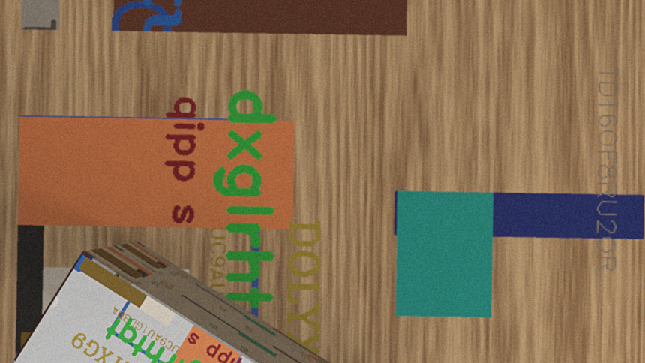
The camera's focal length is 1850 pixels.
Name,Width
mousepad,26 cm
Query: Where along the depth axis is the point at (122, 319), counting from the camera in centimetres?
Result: 64.9
